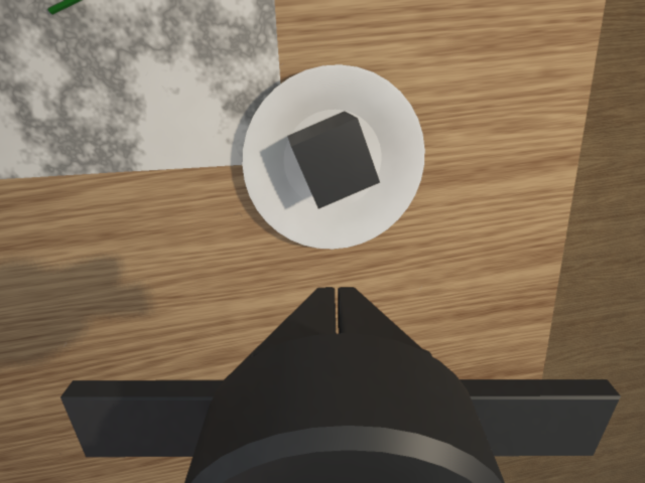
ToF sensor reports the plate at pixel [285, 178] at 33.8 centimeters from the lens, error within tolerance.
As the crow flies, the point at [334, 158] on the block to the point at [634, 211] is 127.9 centimeters.
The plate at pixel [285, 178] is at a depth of 33.8 centimeters.
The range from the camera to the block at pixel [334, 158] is 28.5 centimeters.
